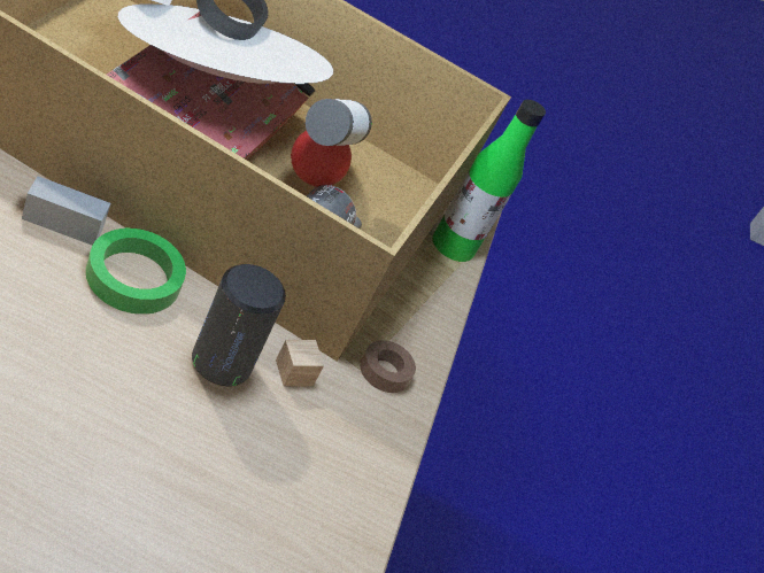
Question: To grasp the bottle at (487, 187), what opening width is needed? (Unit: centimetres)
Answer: 5.8

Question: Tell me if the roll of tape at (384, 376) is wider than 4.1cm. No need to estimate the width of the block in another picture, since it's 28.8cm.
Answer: Yes

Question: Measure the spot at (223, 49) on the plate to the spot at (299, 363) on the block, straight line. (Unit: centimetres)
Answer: 43

